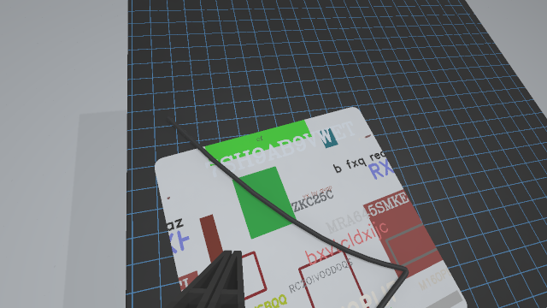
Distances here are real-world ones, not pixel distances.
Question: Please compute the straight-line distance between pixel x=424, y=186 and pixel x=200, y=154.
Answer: The segment joining pixel x=424, y=186 and pixel x=200, y=154 has a length of 33.4 centimeters.

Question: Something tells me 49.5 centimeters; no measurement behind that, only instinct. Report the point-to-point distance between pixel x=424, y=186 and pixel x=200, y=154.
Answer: The Euclidean distance from pixel x=424, y=186 to pixel x=200, y=154 measures 33.4 centimeters.

